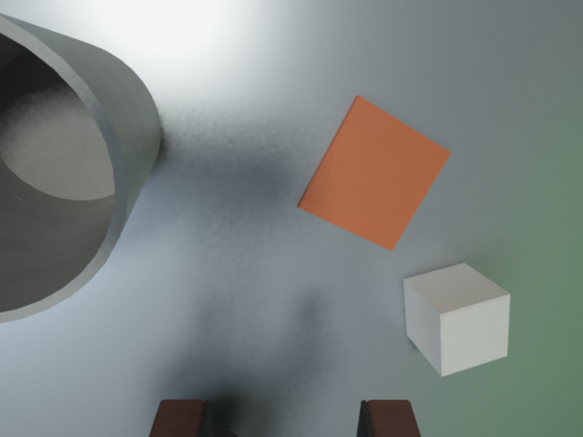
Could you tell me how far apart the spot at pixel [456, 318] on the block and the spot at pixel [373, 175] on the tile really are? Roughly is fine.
9 centimeters

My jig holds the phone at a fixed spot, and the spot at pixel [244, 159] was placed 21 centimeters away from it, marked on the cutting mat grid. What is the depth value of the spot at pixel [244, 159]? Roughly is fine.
21 centimeters

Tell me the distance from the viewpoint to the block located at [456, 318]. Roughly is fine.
22 centimeters

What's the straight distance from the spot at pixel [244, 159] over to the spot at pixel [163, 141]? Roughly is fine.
4 centimeters

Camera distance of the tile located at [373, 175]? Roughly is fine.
23 centimeters

